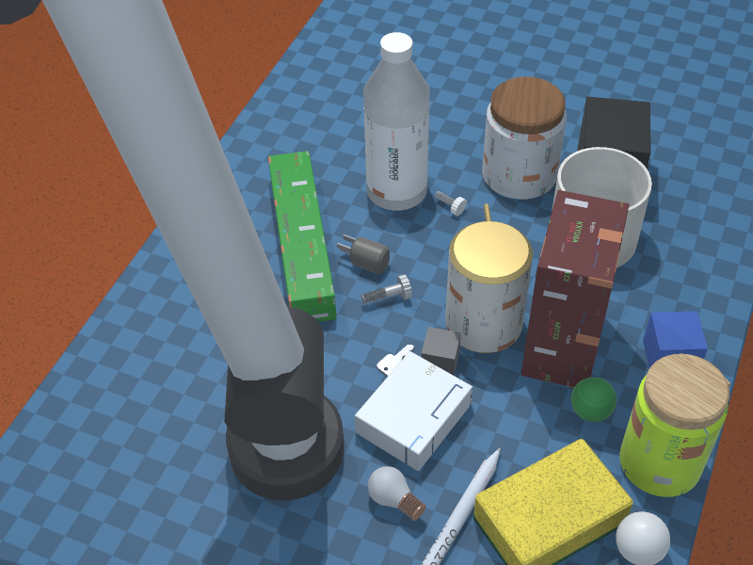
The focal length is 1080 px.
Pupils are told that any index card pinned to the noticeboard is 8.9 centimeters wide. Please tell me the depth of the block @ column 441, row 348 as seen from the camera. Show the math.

Actual size ≈ 3.3 cm
Edges: (424, 346), (458, 354)
Size in the image = √((458 − 424)² + (354 − 346)²) = 35 px
Distance from the camera = focal length × actual size ÷ size in the image = 1080 × 3.3 ÷ 35 = 101.8 cm
